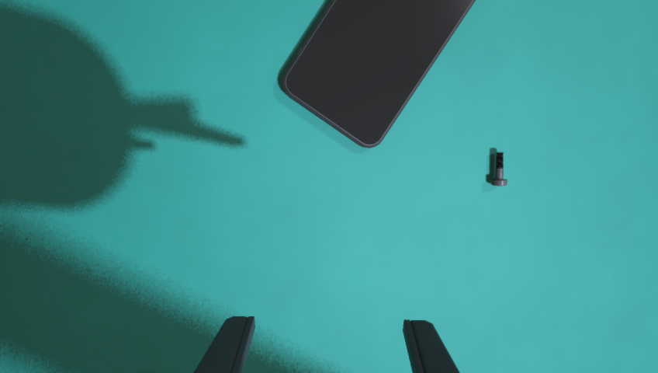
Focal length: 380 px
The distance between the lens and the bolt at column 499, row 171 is 23.8 cm.
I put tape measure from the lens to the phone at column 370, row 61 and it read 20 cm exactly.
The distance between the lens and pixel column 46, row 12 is 18.5 cm.
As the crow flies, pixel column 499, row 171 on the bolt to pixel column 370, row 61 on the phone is 9.8 cm.
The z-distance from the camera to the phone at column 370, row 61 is 20 cm.
